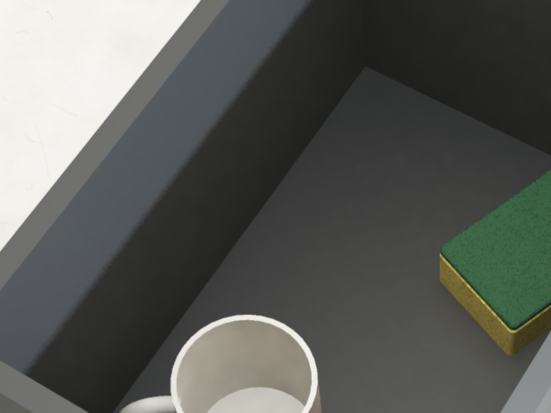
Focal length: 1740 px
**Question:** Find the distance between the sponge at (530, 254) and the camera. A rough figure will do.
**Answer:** about 1.02 metres

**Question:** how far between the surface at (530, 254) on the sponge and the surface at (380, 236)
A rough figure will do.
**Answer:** about 0.1 metres

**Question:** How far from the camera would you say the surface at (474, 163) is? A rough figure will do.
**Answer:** about 1.1 metres

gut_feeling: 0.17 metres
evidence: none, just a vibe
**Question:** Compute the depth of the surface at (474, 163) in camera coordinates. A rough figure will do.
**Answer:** about 1.1 metres

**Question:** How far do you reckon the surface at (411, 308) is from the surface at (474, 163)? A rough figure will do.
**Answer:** about 0.11 metres

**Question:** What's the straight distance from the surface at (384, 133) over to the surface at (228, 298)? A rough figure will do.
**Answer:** about 0.15 metres

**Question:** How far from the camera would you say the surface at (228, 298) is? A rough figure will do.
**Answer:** about 1.07 metres

